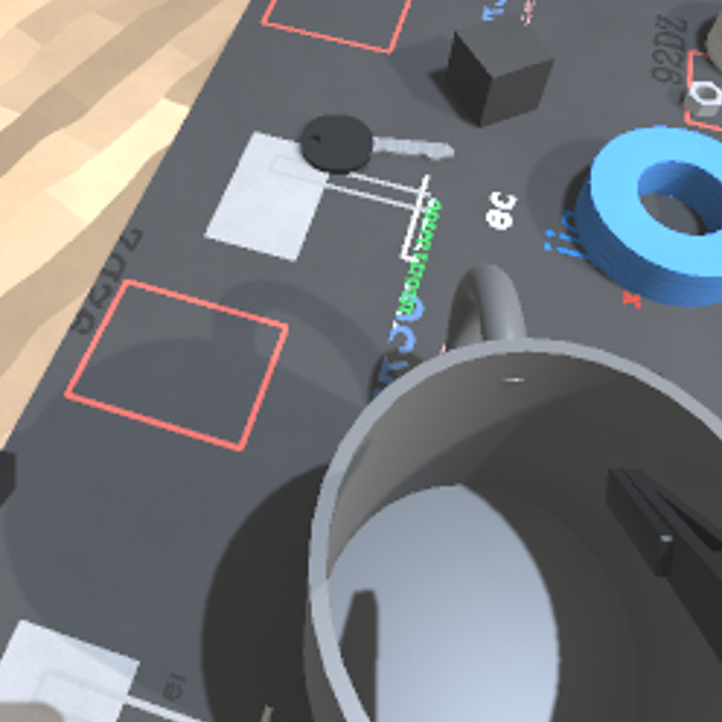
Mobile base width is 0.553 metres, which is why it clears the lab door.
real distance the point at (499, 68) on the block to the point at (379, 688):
0.202 metres.
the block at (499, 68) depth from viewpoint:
0.286 metres.
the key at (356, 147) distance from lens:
0.296 metres.
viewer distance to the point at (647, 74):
0.327 metres.
